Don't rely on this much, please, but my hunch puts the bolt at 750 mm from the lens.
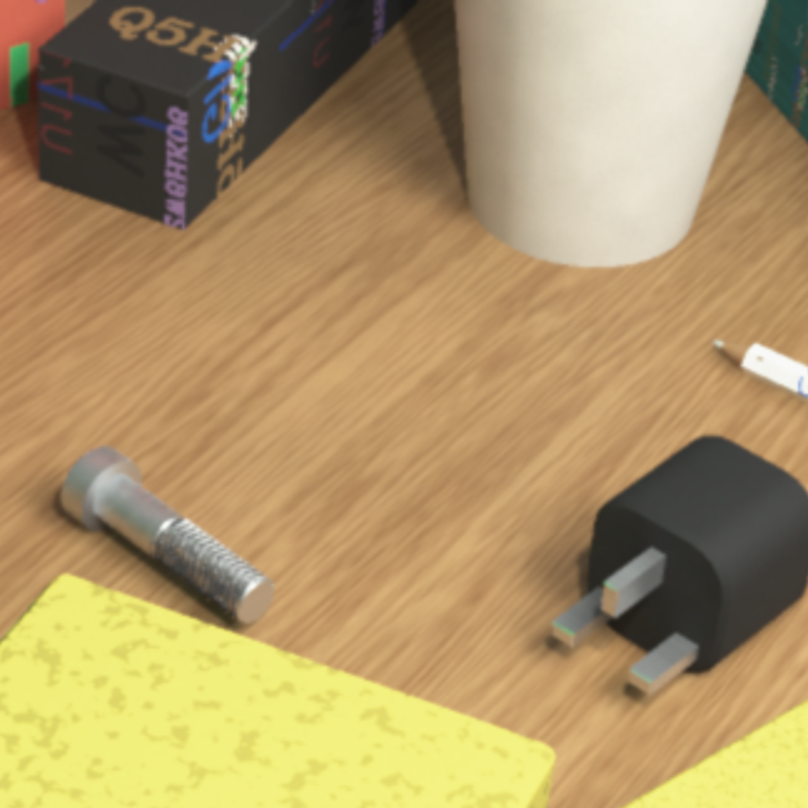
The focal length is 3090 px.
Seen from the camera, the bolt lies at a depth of 701 mm.
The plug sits 674 mm from the camera.
